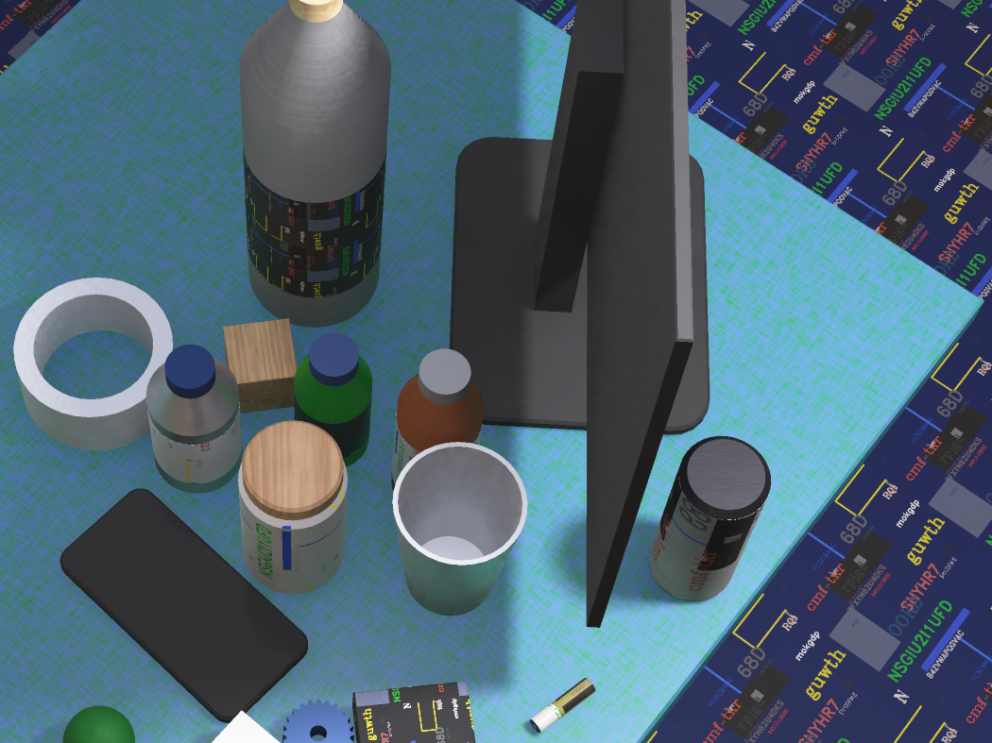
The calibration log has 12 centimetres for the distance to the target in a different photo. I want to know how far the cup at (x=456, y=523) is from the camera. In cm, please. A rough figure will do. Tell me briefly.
137 centimetres or so.
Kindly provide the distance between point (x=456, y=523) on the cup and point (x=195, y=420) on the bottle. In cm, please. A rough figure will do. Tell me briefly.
Roughly 18 centimetres in a straight line.
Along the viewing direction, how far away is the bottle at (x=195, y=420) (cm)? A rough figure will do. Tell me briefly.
Depth: 132 centimetres.
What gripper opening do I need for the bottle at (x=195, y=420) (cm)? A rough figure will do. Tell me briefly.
Approximately 5 centimetres.
